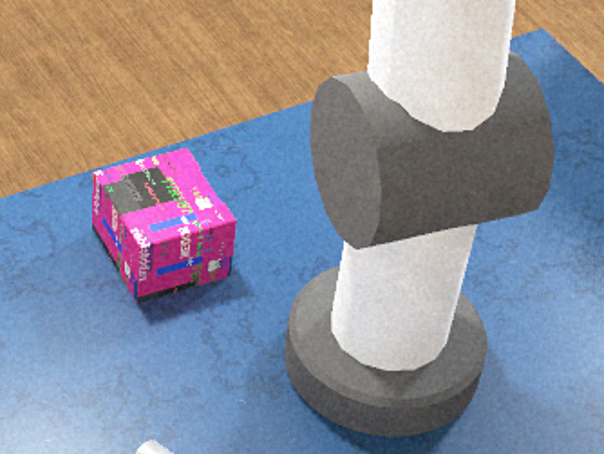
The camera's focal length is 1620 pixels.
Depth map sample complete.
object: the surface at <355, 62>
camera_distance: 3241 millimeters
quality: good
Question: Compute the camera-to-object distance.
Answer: 3241 millimeters

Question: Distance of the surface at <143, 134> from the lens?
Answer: About 3016 millimeters

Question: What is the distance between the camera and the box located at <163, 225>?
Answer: About 1195 millimeters

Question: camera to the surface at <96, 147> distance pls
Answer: About 2977 millimeters

